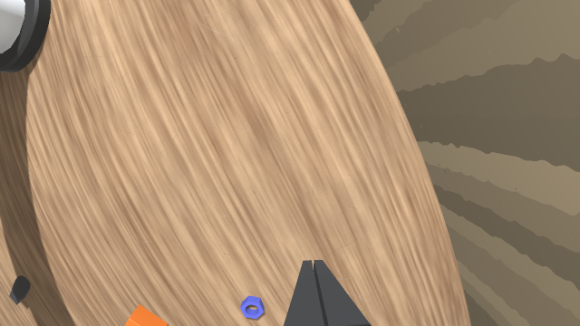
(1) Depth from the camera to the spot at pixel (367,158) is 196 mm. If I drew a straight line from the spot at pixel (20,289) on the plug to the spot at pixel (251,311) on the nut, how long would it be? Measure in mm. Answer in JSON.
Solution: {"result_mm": 237}
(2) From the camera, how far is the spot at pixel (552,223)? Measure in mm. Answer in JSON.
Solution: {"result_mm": 215}
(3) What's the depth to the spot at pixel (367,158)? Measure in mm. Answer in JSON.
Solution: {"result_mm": 196}
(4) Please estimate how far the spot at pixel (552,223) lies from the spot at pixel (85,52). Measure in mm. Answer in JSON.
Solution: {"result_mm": 442}
